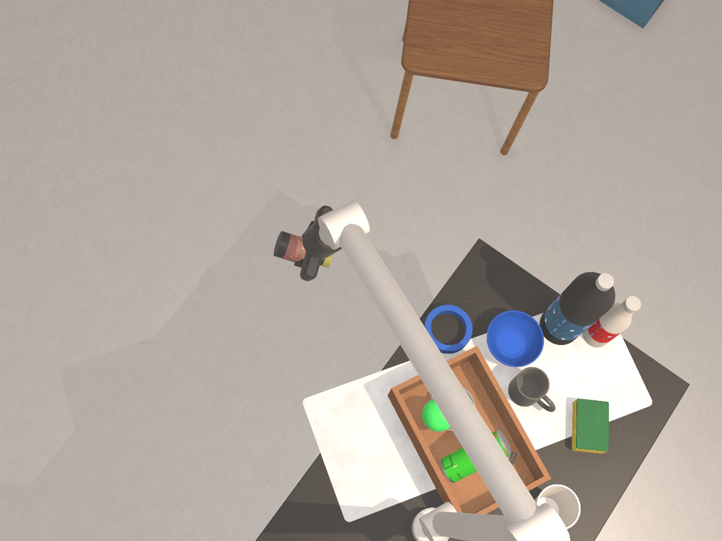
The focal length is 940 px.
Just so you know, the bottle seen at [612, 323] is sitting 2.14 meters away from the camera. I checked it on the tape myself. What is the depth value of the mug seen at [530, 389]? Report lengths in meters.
2.25 meters.
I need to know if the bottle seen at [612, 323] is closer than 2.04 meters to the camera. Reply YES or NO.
NO.
